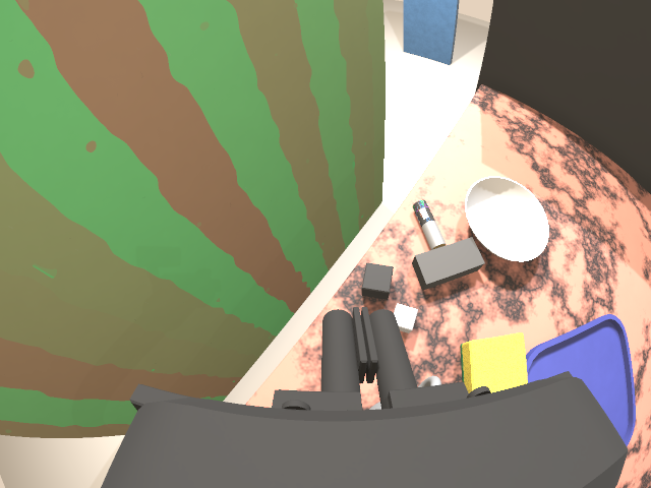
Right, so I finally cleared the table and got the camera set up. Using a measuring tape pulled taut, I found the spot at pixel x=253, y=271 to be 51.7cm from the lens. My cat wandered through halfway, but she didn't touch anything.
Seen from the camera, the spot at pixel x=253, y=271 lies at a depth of 51.7cm.
